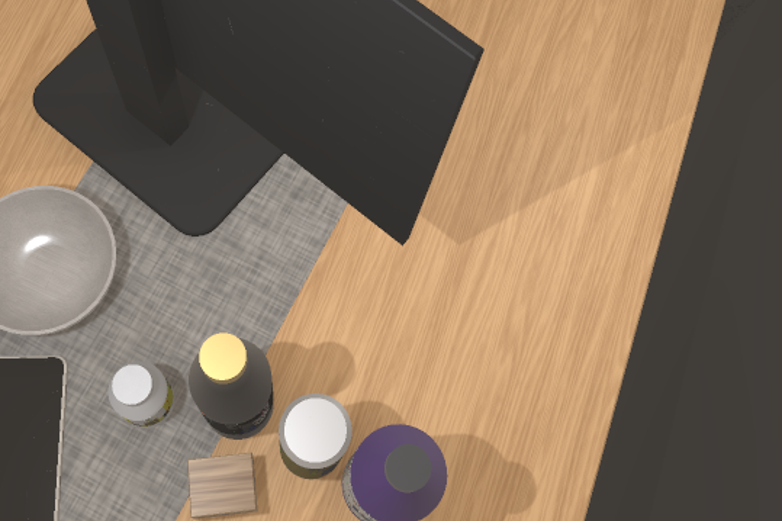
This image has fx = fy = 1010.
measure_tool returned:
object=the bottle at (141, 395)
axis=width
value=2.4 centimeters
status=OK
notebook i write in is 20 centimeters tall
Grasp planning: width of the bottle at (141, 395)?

2.4 centimeters

